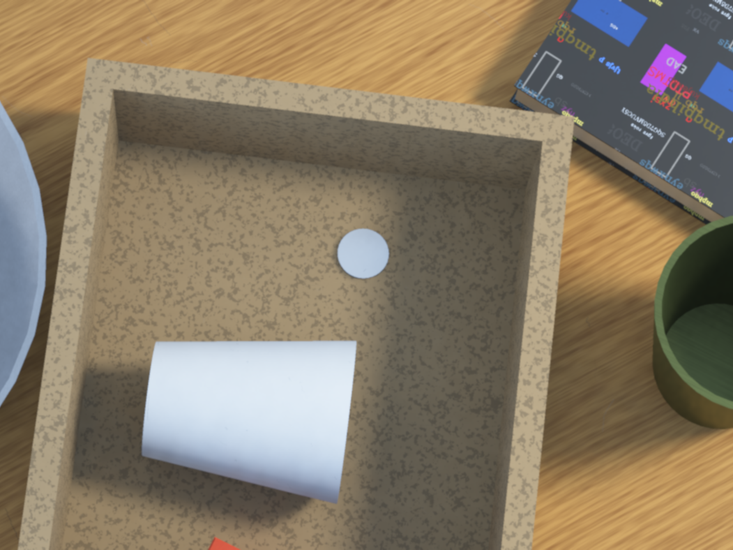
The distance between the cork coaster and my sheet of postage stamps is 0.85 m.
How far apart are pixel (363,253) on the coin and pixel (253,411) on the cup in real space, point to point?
0.1 m
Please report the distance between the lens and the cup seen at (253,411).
1.2 m
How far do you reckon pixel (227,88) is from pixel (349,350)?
0.1 m
